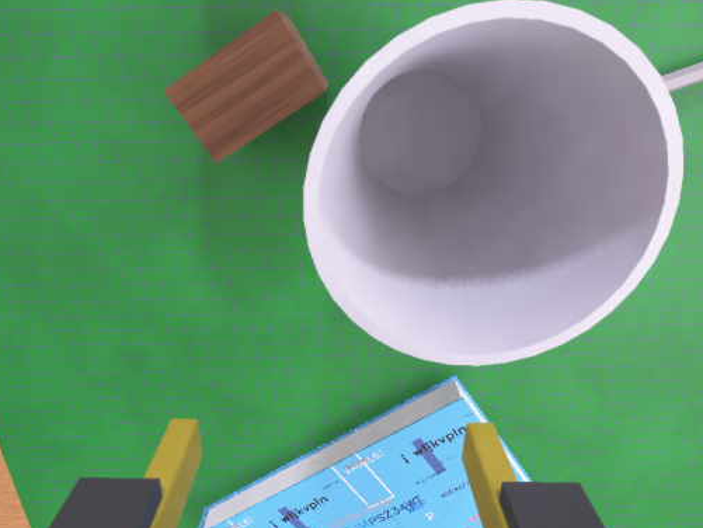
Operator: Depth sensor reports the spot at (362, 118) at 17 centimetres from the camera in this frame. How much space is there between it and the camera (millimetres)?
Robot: That's given as 170 mm.
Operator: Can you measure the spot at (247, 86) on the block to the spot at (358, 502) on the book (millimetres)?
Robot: It comes to 191 mm.
